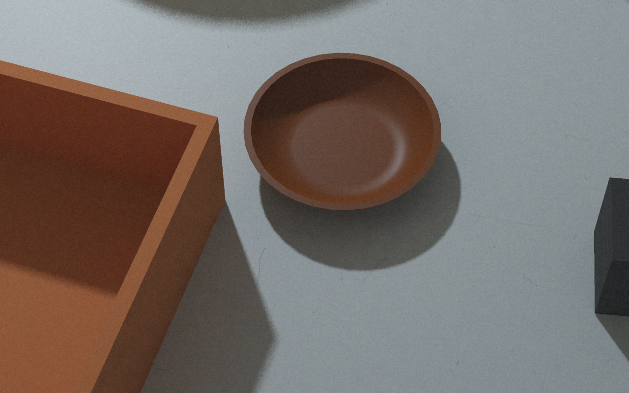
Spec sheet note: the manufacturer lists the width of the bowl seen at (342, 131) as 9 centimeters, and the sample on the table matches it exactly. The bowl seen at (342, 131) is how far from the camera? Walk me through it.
Real size = 9.0 cm (from the question)
Endpoints: (244, 128), (440, 134)
Apparent size = √((440 - 244)² + (134 - 128)²) = 196 px
Focal length ≈ 1440 px
Depth = focal length × real size / apparent size = 1440 × 9.0 / 196 = 66.1 cm
